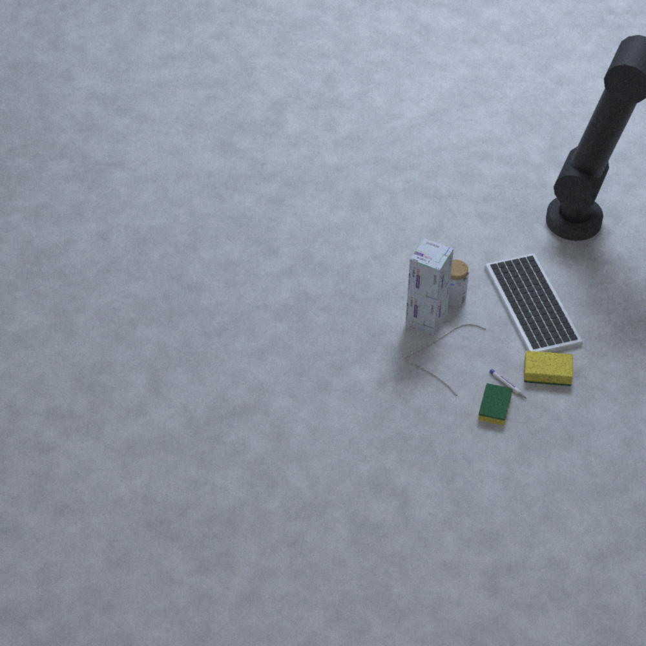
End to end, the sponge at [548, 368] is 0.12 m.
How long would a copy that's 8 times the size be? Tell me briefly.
That comes to 0.96 m.
